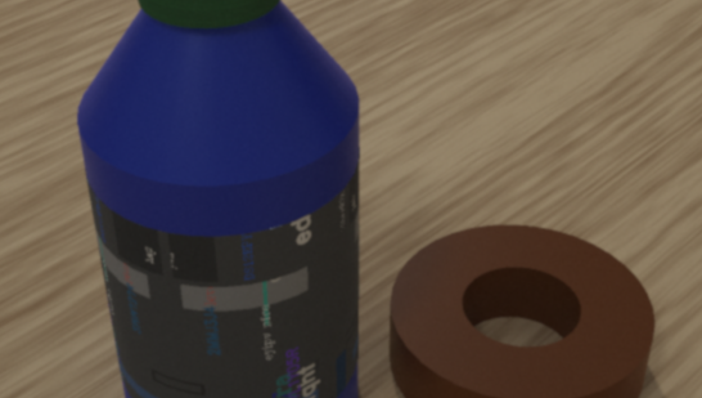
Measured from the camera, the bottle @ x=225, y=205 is 0.24 m away.
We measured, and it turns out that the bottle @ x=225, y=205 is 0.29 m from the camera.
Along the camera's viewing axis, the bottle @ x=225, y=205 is 0.29 m out.
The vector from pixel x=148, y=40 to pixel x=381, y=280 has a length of 0.17 m.
